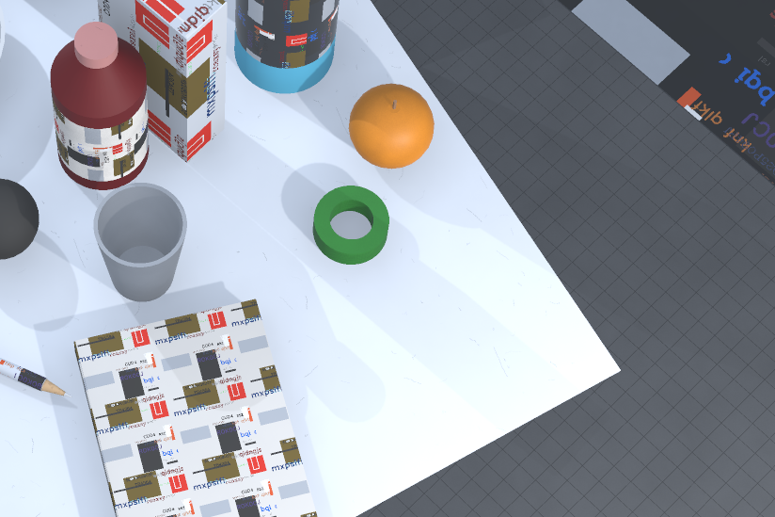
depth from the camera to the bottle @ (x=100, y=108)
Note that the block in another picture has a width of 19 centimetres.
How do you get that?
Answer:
Physical size ≈ 6.6 cm
Opposite edges: (53, 107), (147, 103)
Apparent size = √((147 - 53)² + (107 - 103)²) = 94 px
Focal length ≈ 2570 px
Depth = focal length × physical size / apparent size = 2570 × 6.6 / 94 = 180.4 cm
